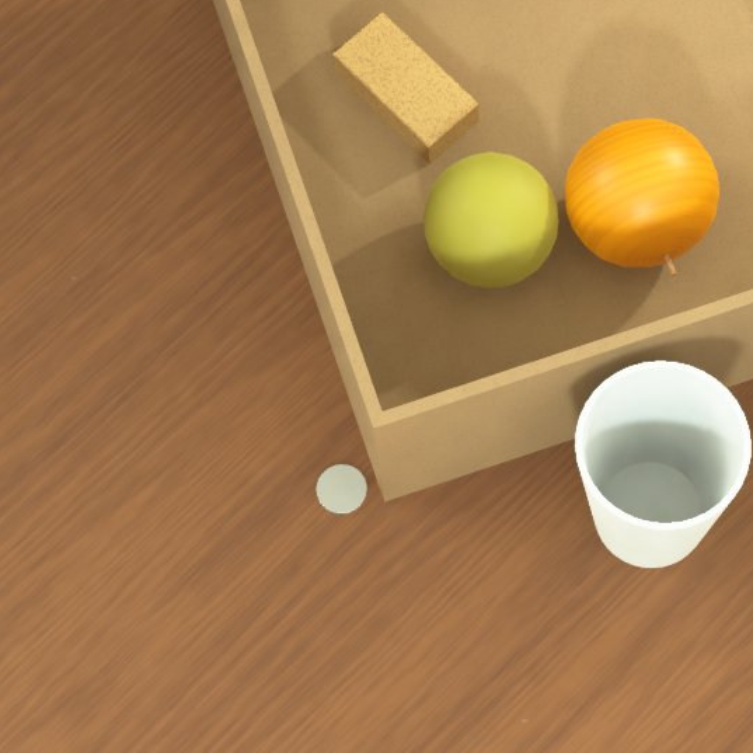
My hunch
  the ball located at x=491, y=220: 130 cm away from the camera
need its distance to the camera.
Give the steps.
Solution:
Real size ~ 6.5 cm
Edge pixels: (424, 220), (557, 220)
Apparent size = 557 - 424 = 133 px
Focal length ~ 2650 px
Depth = focal length * real size / apparent size = 2650 * 6.5 / 133 = 129.5 cm
